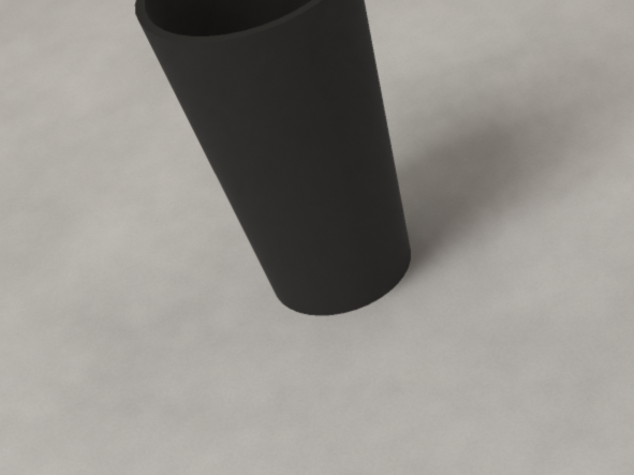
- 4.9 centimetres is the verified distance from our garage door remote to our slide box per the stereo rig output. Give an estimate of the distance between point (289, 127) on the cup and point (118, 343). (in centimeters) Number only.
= 11.1
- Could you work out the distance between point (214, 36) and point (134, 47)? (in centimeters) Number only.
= 24.1
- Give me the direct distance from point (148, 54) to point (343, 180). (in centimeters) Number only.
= 21.4
